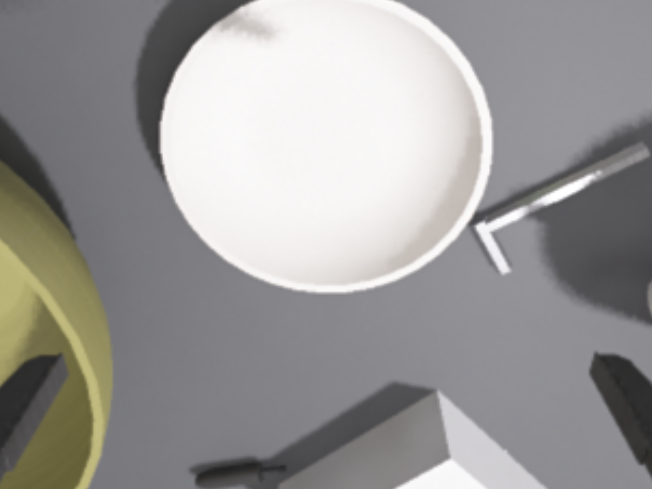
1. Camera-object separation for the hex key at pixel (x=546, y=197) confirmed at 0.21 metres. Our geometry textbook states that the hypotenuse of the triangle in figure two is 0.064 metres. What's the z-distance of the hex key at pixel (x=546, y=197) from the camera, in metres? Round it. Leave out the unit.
0.21
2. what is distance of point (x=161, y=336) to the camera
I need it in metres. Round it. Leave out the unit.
0.26
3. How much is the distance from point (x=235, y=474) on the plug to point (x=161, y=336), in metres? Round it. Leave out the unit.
0.09
